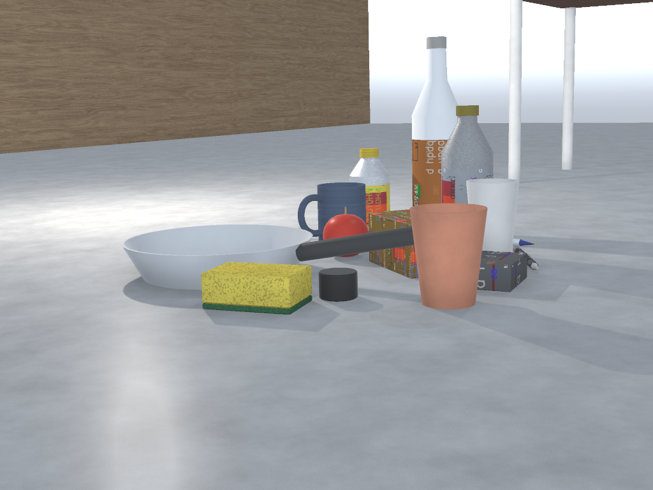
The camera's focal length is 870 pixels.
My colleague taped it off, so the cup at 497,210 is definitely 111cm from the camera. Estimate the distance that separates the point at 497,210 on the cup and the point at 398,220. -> ~13cm
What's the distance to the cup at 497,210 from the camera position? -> 111cm
